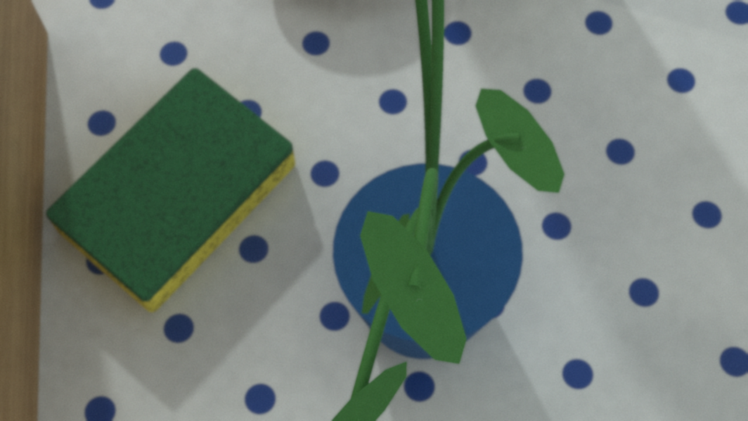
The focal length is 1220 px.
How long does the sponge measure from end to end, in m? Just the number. 0.111
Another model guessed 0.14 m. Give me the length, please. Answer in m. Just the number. 0.111
